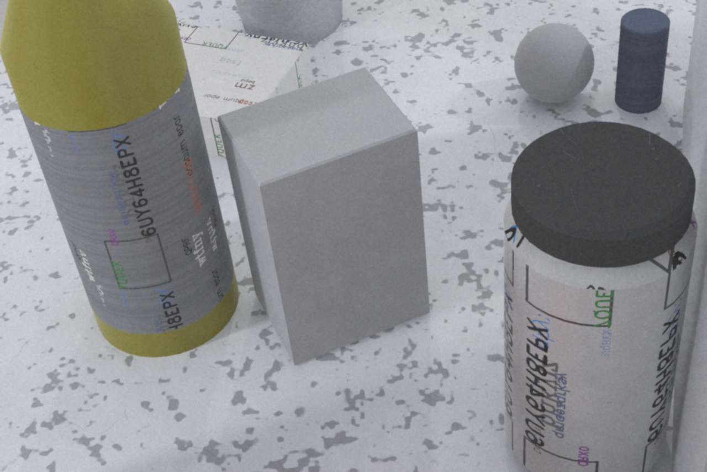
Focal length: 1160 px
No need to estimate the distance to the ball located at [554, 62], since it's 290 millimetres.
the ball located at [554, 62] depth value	290 millimetres
